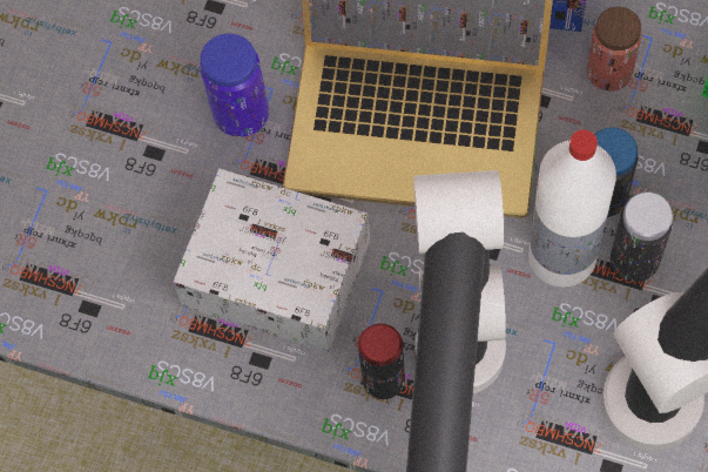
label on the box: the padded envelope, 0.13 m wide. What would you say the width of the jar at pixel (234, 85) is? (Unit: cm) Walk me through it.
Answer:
Depth ≈ 199.3 cm
Endpoints: (206, 92), (262, 78)
Apparent span = sqrt((262 - 206)^2 + (92 - 78)^2) = 58 px
Focal length ≈ 1600 px
True span = depth * apparent span / focal length = 199.3 * 58 / 1600 = 7.2 cm
